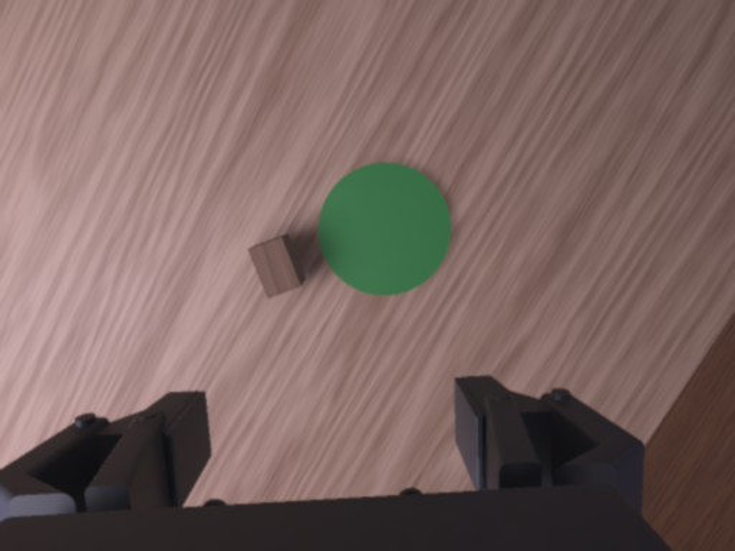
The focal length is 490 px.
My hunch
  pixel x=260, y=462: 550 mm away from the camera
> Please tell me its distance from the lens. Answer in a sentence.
The distance from the camera to pixel x=260, y=462 is 395 mm.
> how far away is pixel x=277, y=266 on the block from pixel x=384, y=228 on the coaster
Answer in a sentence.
The direct distance between pixel x=384, y=228 on the coaster and pixel x=277, y=266 on the block works out to 84 mm.
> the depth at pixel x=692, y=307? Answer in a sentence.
Relative to the camera, pixel x=692, y=307 sits at a depth of 387 mm.
